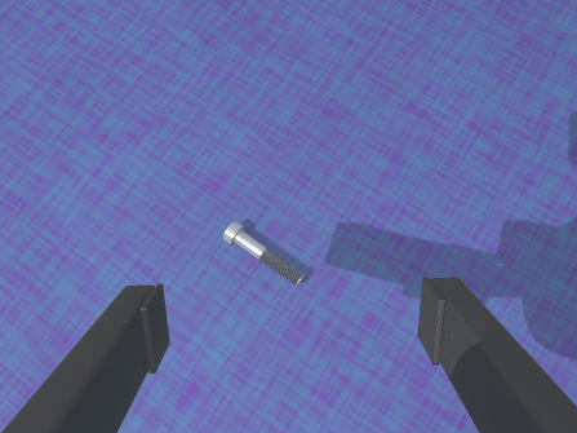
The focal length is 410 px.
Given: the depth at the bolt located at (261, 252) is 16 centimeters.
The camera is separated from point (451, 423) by 14.8 centimeters.
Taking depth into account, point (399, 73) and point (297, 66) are 4.6 centimeters apart.
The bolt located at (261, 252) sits 16 centimeters from the camera.
